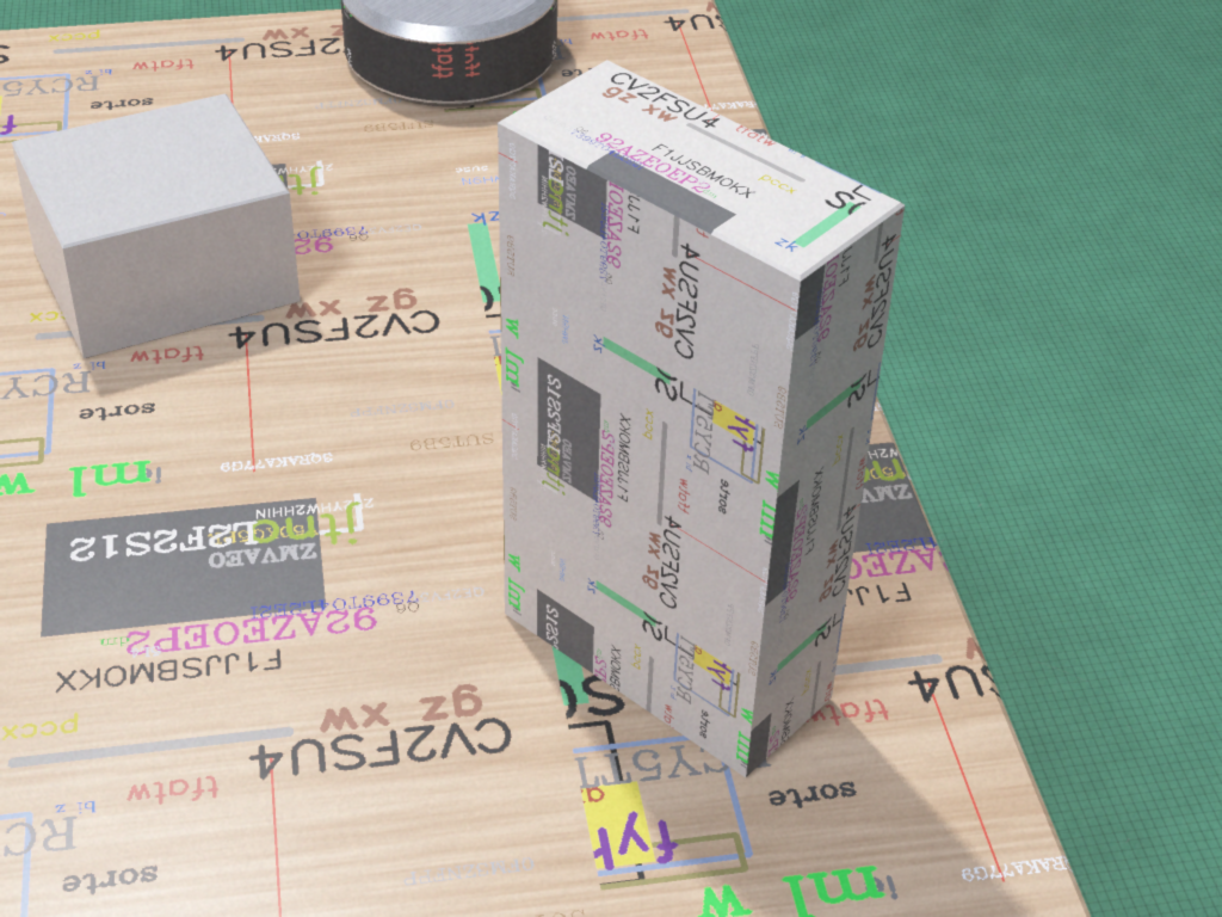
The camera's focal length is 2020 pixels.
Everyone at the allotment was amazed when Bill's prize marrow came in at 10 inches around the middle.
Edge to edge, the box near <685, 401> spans 3.8 inches.
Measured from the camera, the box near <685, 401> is 18.8 inches away.
